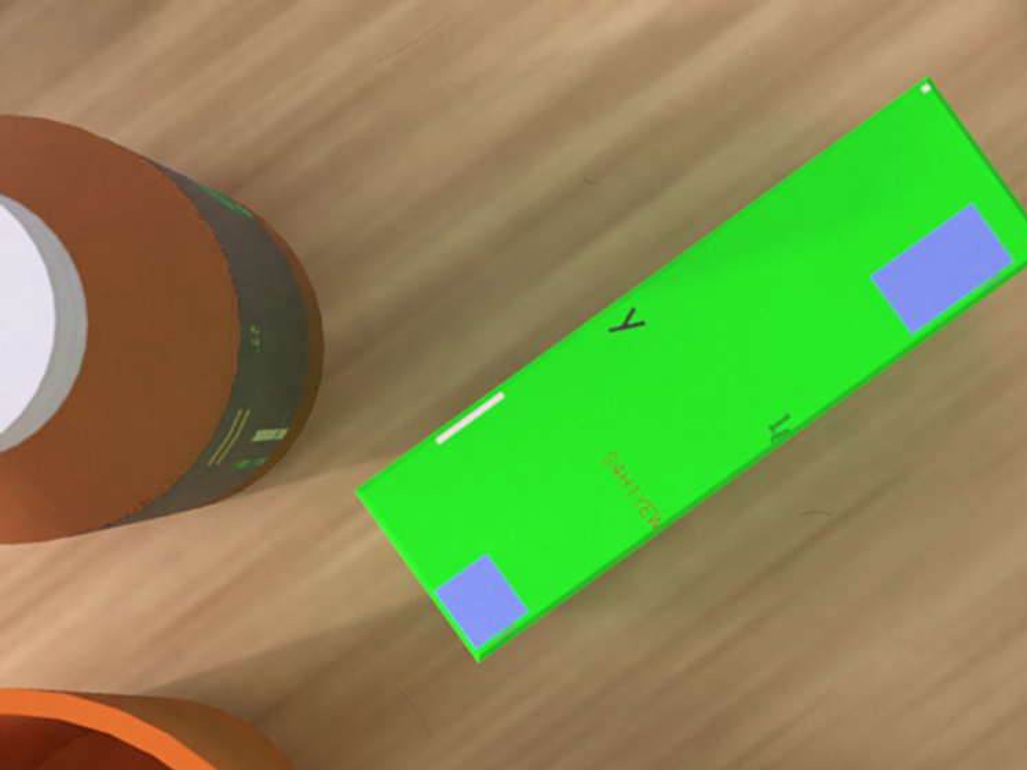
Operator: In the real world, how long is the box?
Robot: 8.5 cm
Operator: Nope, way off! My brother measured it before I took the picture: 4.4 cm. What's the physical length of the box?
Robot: 4.4 cm
